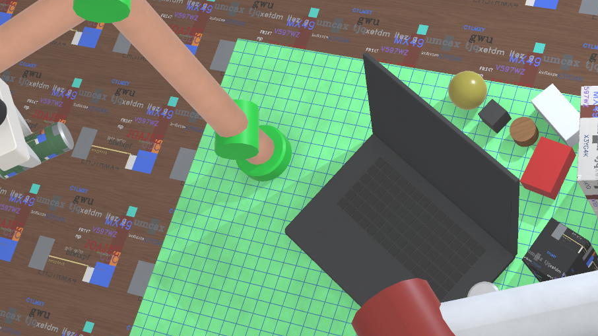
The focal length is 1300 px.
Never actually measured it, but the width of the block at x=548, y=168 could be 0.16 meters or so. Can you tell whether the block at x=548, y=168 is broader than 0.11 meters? no
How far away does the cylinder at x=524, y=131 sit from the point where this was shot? 2.17 meters
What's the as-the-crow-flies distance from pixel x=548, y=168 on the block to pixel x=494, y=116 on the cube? 0.14 meters
